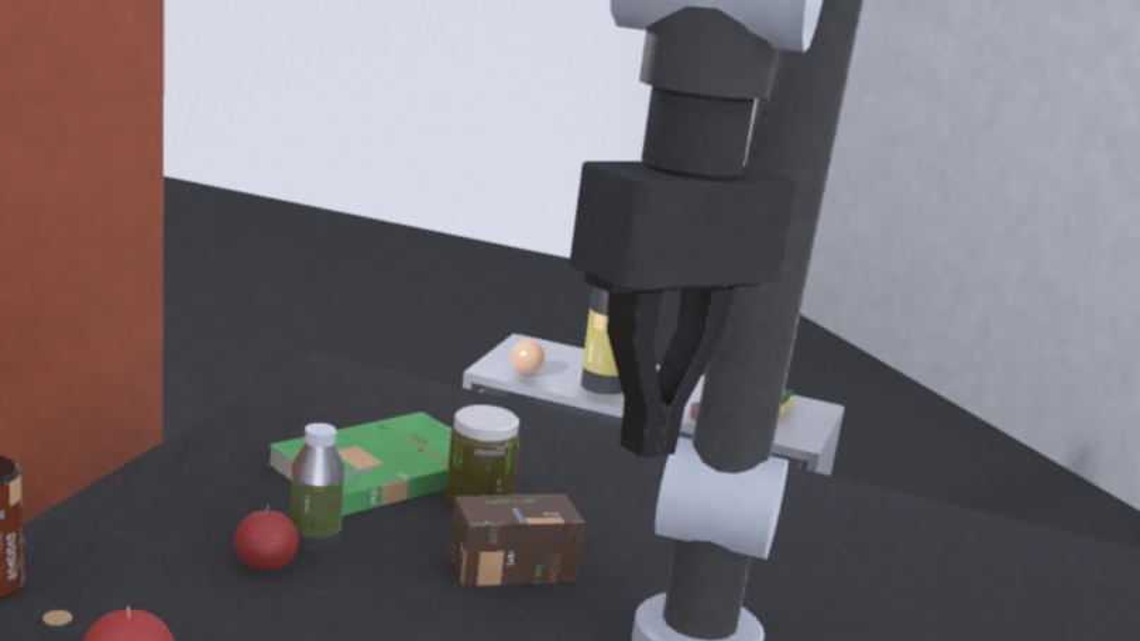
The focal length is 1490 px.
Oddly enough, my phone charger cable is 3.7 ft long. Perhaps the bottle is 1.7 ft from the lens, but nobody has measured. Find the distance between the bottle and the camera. Approx. 4.9 ft
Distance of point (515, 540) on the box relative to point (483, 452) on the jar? Approx. 0.5 ft
